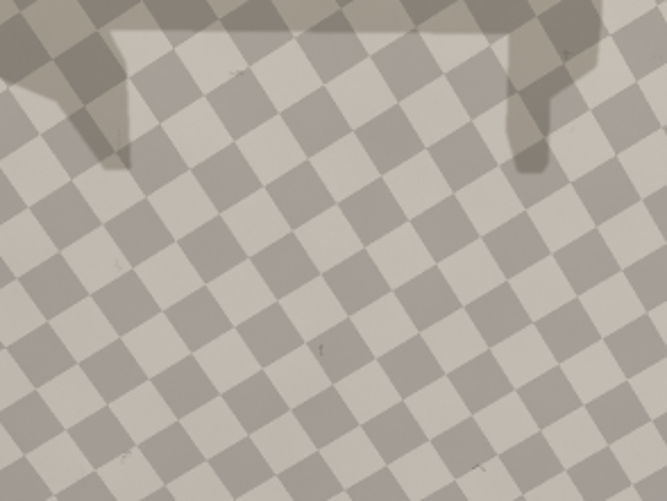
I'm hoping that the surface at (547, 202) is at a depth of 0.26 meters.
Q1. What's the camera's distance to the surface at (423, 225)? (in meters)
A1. 0.2 meters

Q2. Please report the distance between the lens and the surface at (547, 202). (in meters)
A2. 0.2 meters

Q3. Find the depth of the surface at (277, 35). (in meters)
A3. 0.19 meters

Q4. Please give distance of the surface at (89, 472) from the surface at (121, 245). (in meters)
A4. 0.06 meters

